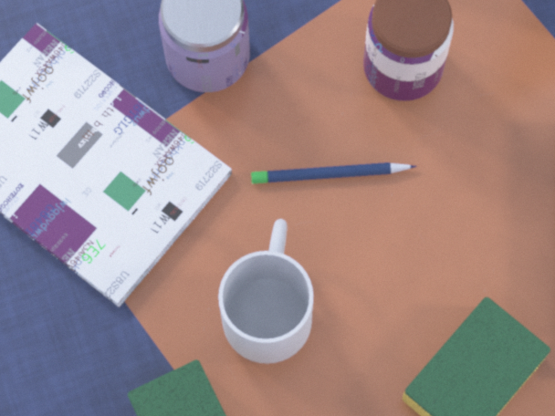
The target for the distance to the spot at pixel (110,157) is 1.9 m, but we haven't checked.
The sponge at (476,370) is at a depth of 1.2 m.
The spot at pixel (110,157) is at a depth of 1.3 m.
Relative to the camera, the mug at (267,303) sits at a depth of 1.3 m.
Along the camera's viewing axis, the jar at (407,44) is 1.2 m out.
